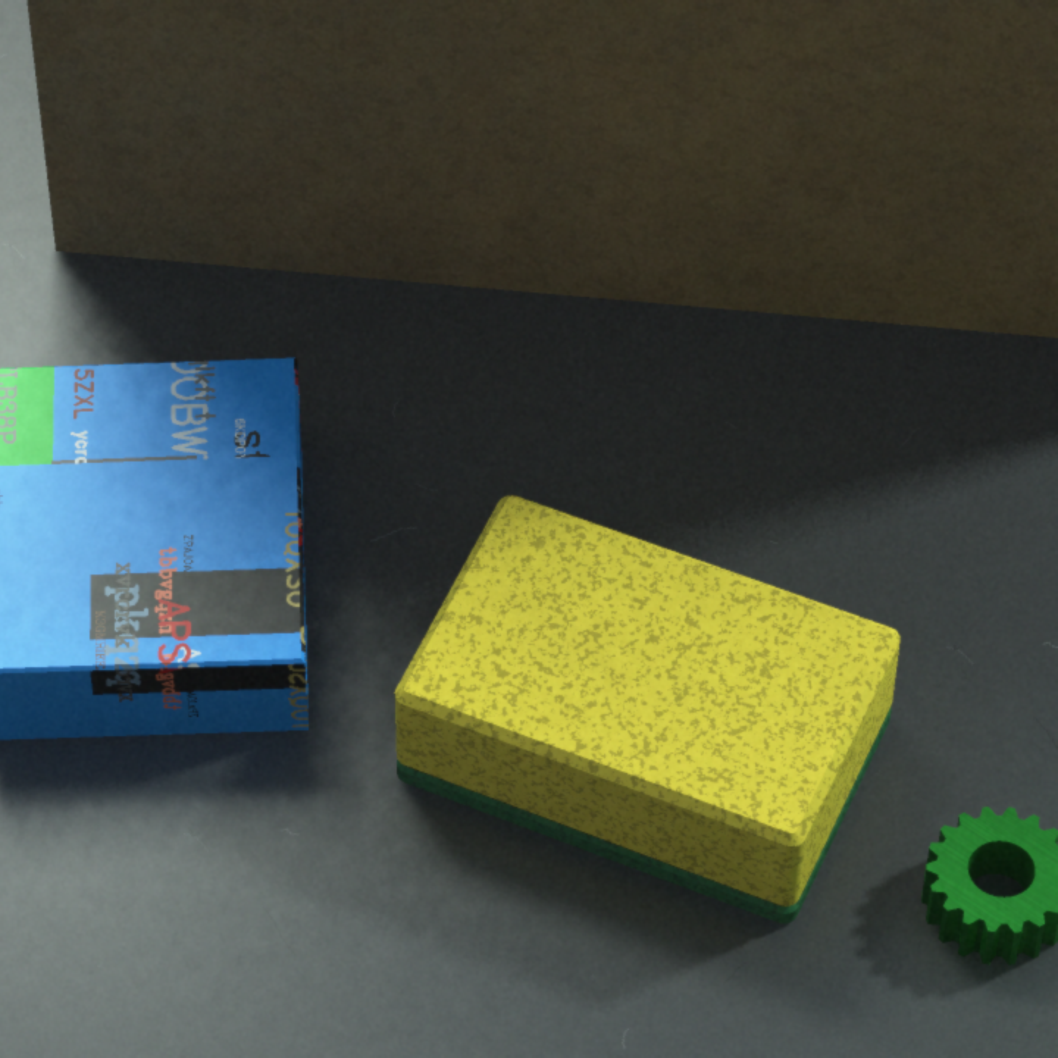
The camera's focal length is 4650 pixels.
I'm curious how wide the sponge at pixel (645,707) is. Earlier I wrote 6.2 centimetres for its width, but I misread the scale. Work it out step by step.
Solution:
Distance ~ 100.2 cm
Edges: (588, 849), (696, 560)
Span in the image = sqrt((696 - 588)**2 + (849 - 560)**2) = 309 px
True span = distance * span in the image / focal length = 100.2 * 309 / 4650 = 6.7 cm
